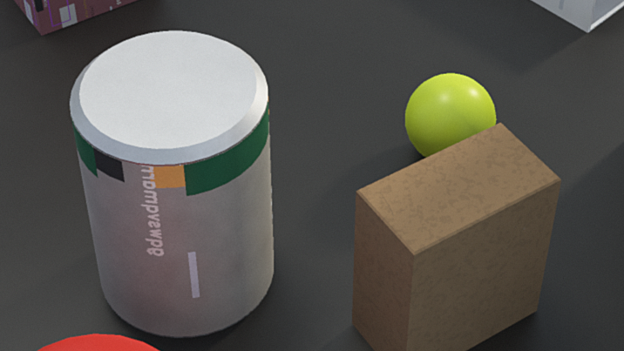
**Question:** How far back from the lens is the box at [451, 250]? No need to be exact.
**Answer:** 0.48 m

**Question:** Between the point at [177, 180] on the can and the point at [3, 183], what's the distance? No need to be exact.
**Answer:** 0.16 m

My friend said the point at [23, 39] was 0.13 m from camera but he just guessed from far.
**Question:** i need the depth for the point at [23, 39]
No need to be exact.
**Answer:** 0.68 m

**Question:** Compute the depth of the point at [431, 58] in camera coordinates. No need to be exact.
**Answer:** 0.67 m

